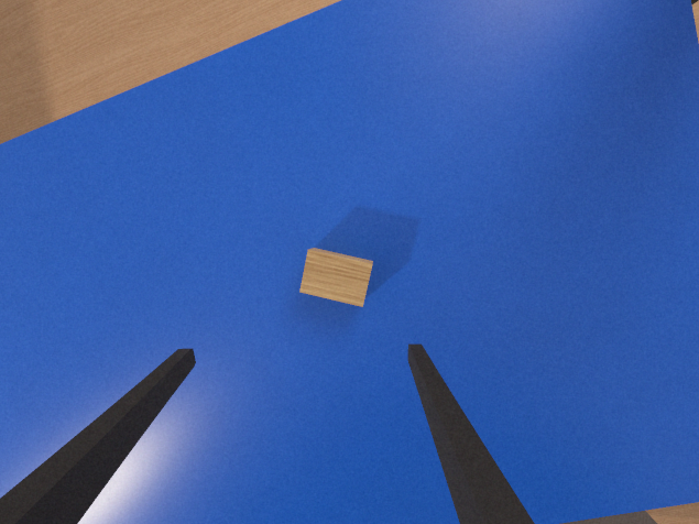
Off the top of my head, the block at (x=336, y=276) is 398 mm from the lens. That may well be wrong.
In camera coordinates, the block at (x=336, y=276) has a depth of 224 mm.
